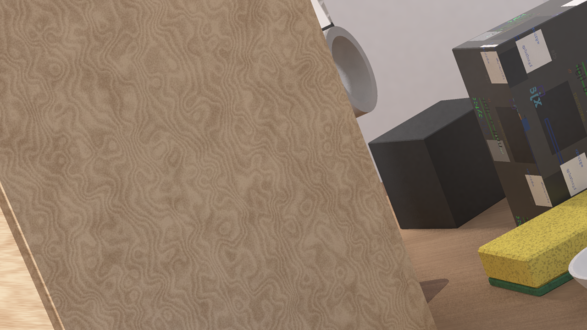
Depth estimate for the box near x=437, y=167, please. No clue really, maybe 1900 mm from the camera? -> 1406 mm
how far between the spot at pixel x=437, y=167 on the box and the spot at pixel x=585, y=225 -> 221 mm
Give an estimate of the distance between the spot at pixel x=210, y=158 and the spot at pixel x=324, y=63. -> 116 mm
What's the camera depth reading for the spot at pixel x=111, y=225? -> 999 mm
